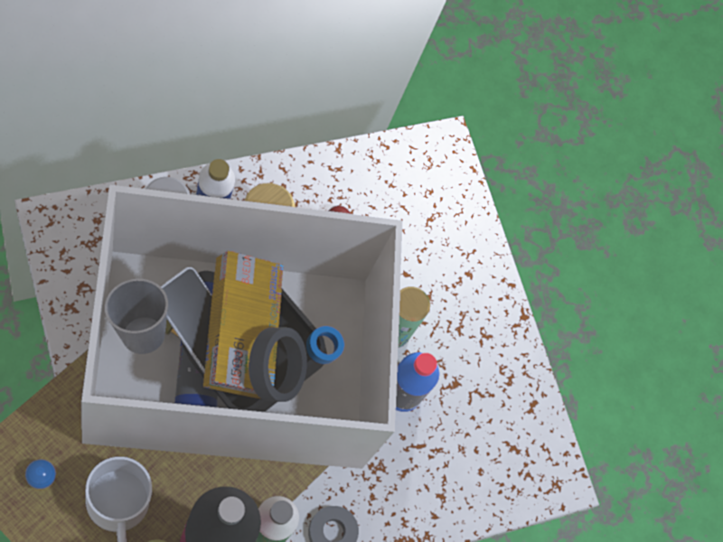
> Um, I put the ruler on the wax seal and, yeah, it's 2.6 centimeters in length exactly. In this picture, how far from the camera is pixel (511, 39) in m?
3.36 m.
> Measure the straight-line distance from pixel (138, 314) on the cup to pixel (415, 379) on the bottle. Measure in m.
0.39 m.
